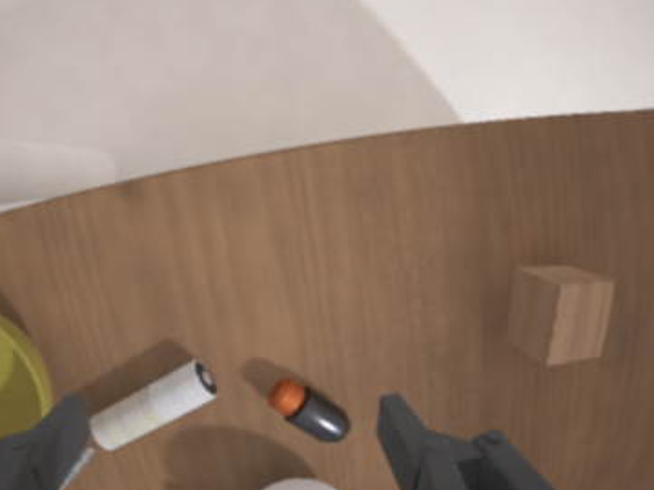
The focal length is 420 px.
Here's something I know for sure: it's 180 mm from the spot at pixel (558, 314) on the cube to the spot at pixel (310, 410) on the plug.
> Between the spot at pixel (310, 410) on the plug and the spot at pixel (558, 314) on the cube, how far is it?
180 mm
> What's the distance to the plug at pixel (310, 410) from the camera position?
270 mm
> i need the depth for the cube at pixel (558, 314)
258 mm
